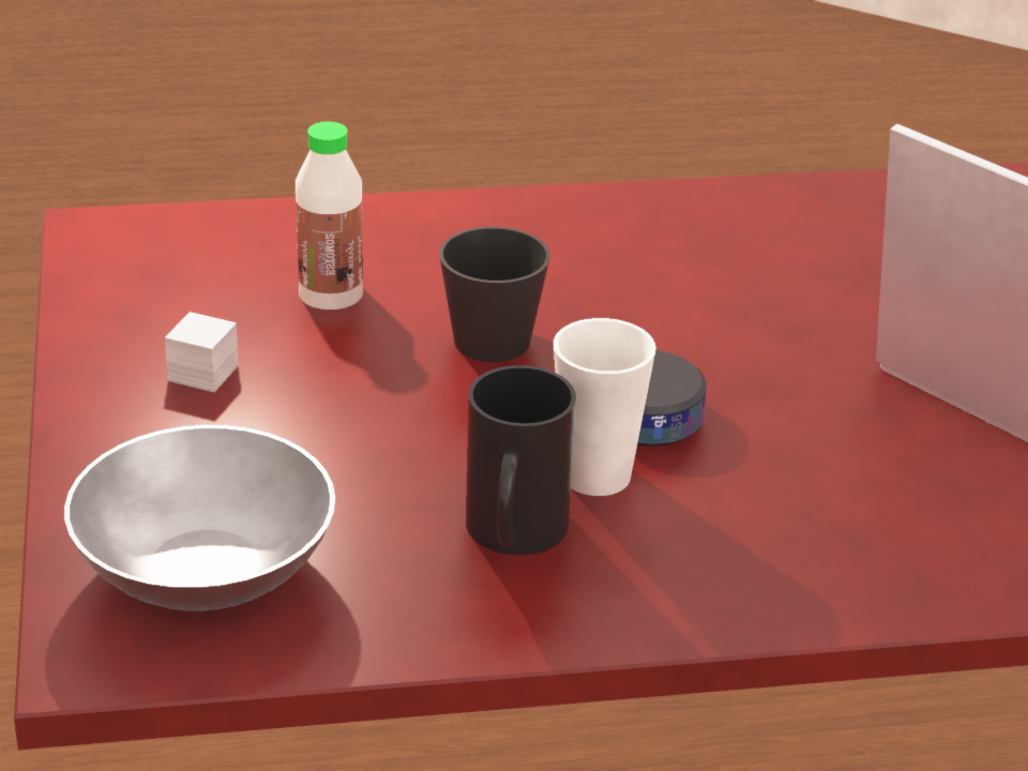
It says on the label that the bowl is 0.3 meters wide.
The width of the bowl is 0.3 meters.
